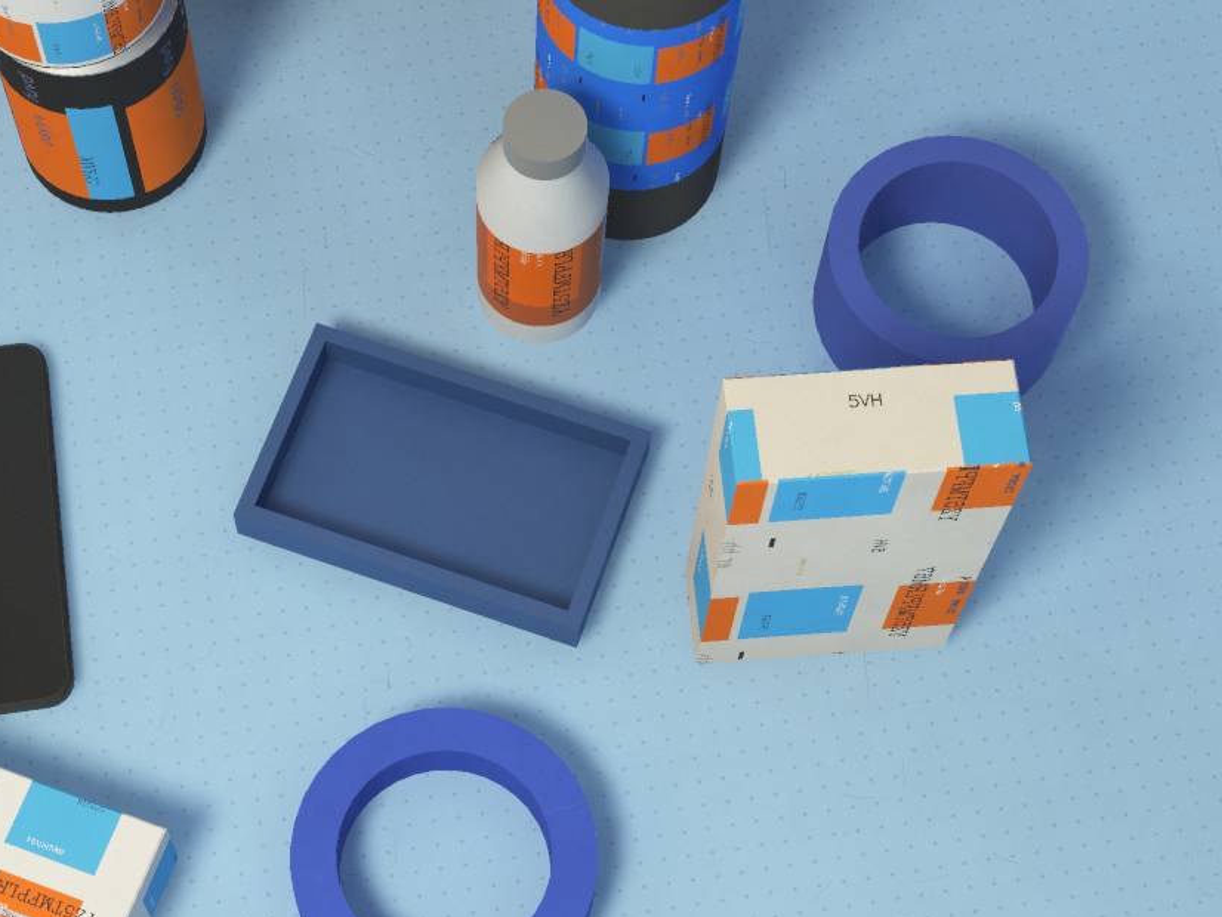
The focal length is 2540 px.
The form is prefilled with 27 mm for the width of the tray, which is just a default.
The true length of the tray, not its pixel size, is 138 mm.
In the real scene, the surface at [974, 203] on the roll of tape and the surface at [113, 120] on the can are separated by 337 mm, point to point.
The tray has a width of 88 mm.
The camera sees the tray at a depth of 972 mm.
